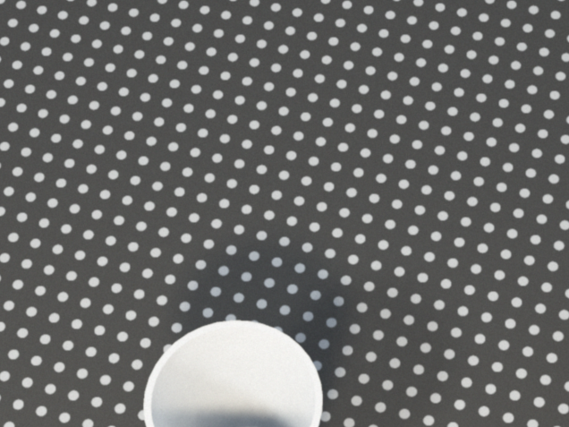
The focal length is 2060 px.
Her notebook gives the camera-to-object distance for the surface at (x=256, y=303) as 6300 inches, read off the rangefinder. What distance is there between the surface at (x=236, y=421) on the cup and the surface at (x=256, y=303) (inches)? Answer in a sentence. I'd say 2.8 inches.
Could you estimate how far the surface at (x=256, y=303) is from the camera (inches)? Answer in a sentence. About 41.5 inches, going by the photo. Is 6300 inches a typo?
